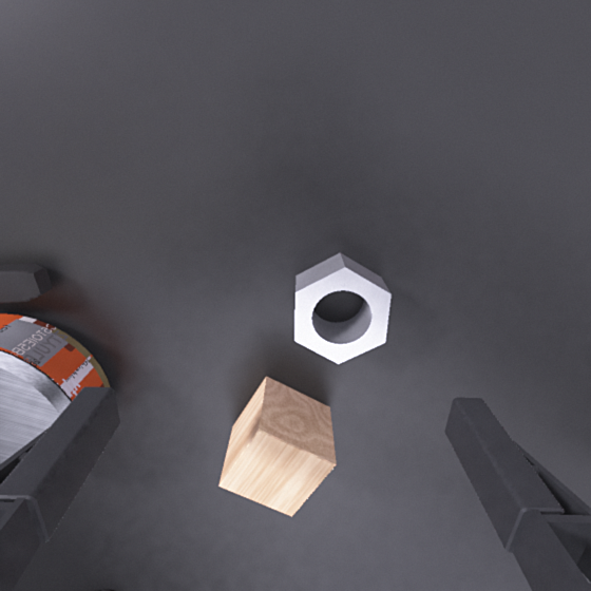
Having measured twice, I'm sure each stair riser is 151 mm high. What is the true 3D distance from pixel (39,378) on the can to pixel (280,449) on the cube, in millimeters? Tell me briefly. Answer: About 104 mm, straight-line.
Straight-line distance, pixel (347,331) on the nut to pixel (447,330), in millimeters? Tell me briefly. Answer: Roughly 51 mm.
